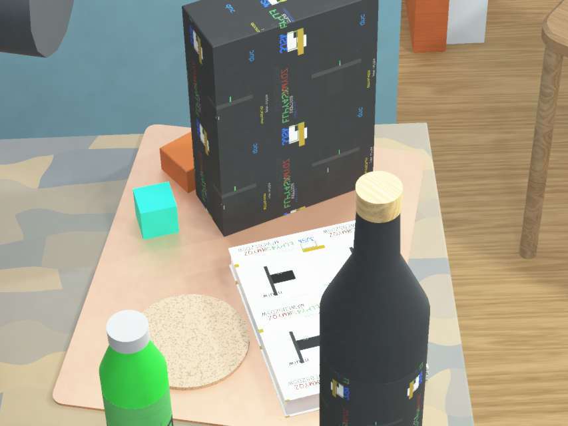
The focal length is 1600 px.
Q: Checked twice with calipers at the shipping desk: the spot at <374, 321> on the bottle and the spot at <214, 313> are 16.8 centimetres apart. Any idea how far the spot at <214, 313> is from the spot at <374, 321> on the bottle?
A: 16.8 centimetres.
